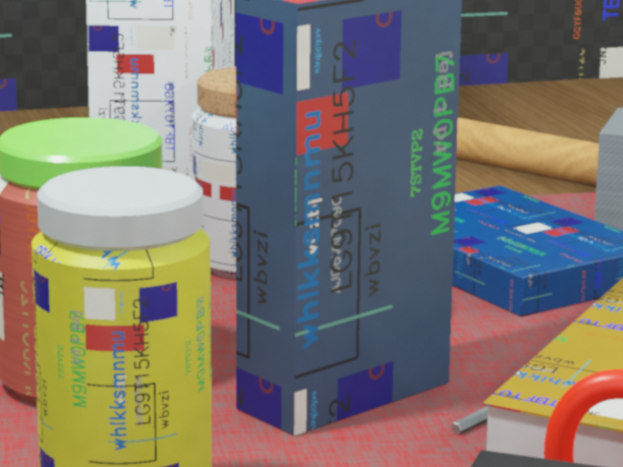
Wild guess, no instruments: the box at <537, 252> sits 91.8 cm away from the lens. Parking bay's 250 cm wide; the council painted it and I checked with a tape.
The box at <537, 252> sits 93.8 cm from the camera.
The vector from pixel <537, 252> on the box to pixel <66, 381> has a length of 34.7 cm.
